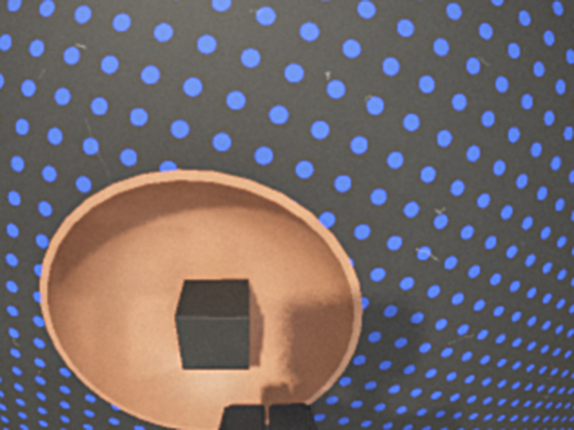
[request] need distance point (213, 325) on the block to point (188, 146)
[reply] Around 2.7 inches.
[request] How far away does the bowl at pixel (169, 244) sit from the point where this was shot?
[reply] Around 6 inches.
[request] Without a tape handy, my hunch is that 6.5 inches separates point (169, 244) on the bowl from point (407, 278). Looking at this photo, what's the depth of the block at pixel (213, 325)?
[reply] Around 5.3 inches.
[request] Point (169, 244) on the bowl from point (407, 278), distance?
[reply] Around 4.3 inches.
